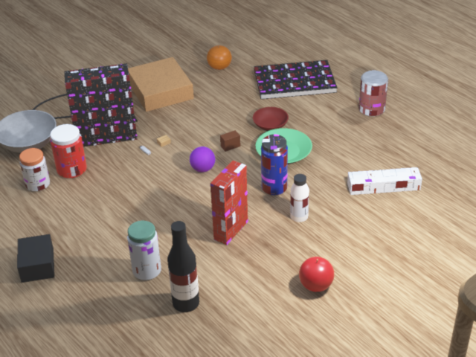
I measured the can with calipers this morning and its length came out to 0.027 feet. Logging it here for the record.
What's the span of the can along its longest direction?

About 0.4 feet, going by the photo. Is 0.027 feet a typo?

